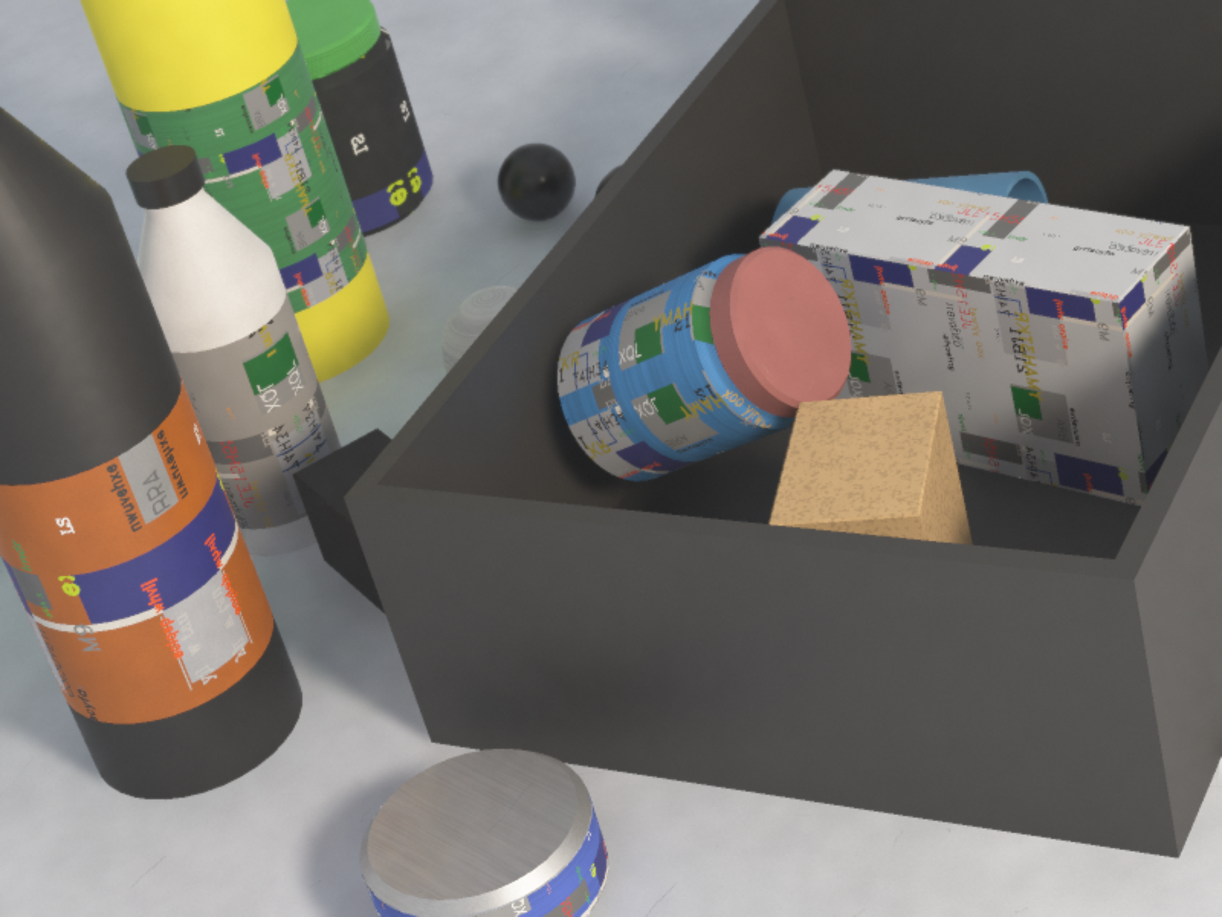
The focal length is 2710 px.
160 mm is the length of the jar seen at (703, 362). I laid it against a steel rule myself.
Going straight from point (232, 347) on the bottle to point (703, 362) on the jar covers 299 mm.
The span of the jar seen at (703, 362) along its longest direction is 160 mm.
